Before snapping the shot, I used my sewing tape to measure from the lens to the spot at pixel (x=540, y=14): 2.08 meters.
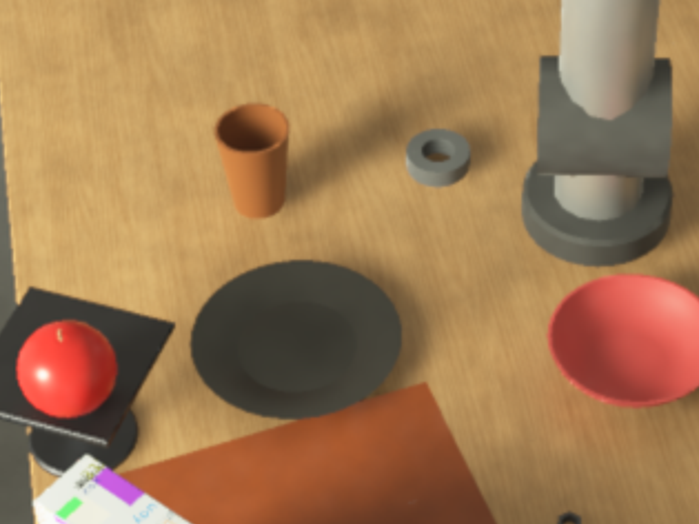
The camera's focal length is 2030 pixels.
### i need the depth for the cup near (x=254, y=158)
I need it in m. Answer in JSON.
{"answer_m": 1.83}

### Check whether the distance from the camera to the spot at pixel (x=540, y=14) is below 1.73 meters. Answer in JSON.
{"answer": false}

